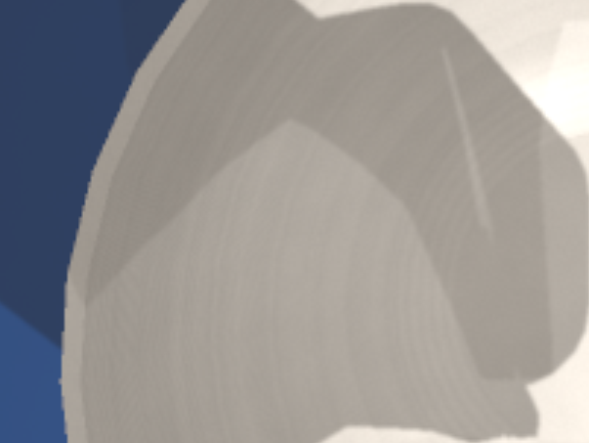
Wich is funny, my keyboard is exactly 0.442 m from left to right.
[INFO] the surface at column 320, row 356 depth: 0.169 m.
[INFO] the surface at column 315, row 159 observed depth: 0.159 m.
